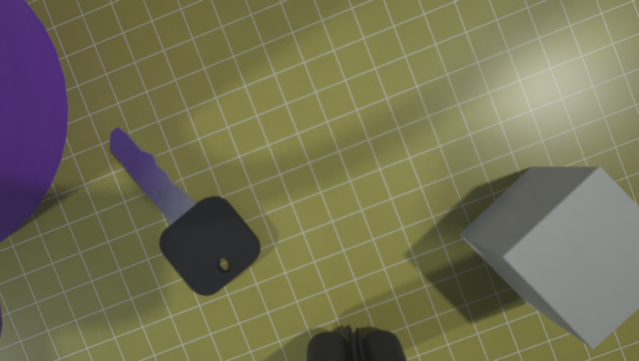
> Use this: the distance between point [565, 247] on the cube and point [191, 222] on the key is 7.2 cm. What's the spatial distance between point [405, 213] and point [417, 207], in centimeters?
0.3
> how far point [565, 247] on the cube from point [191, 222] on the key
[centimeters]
7.2
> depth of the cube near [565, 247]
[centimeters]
6.4
